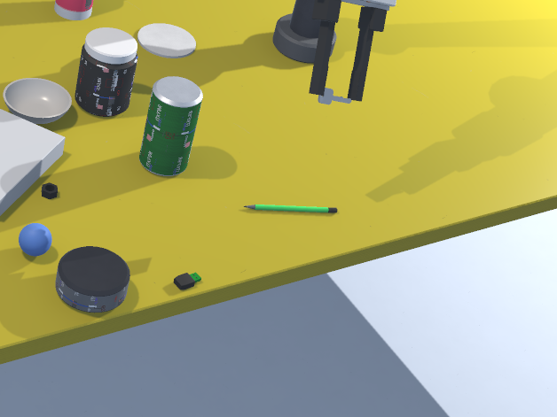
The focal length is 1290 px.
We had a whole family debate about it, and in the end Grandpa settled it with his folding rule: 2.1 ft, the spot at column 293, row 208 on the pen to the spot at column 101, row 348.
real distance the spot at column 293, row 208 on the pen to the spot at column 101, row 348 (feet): 2.1
